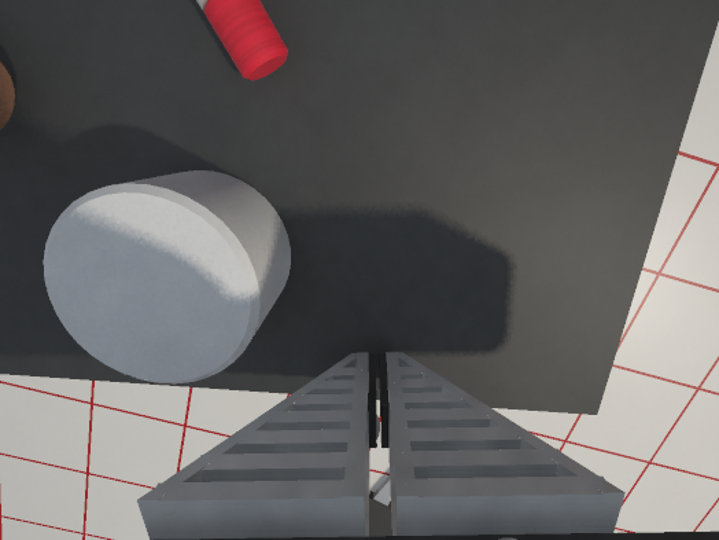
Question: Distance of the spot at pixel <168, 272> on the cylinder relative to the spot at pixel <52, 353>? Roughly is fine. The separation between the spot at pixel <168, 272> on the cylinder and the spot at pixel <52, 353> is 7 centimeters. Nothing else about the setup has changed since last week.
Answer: It's 7 centimeters, as stated.

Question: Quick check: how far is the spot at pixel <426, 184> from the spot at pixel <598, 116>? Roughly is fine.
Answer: Straight line: 4 centimeters.

